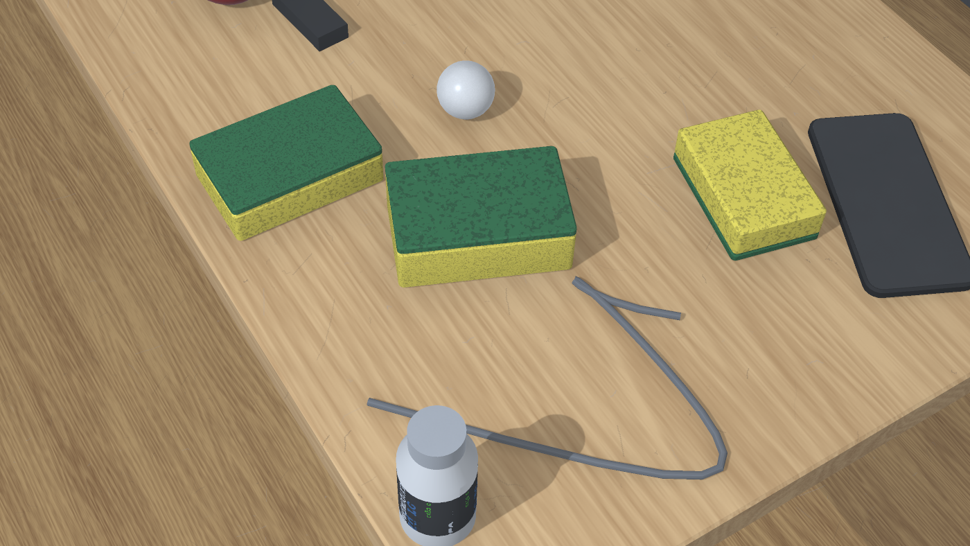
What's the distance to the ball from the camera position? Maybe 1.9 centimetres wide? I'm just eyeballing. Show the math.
Actual size ≈ 3.8 cm
Edge pixels: (437, 89), (494, 89)
Size in the image = 494 − 437 = 57 px
Focal length ≈ 1350 px
Depth = focal length × actual size ÷ size in the image = 1350 × 3.8 ÷ 57 = 90.0 cm
